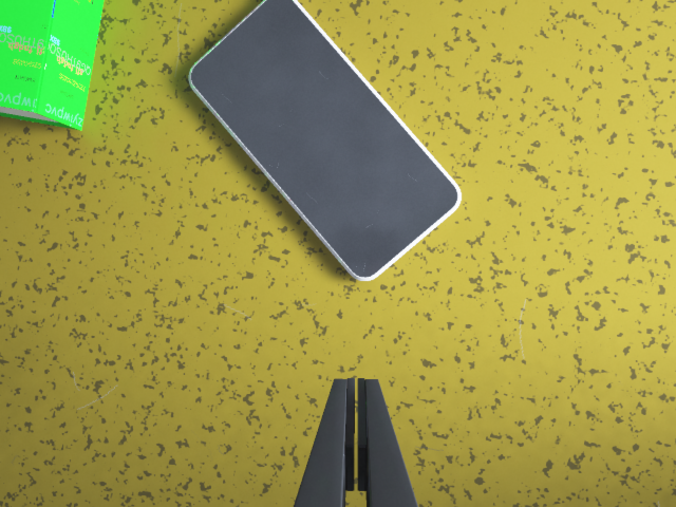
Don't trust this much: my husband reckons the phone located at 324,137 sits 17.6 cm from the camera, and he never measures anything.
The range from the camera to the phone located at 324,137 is 23.6 cm.
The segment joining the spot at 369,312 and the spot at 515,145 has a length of 11.7 cm.
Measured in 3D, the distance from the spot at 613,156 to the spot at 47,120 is 30.7 cm.
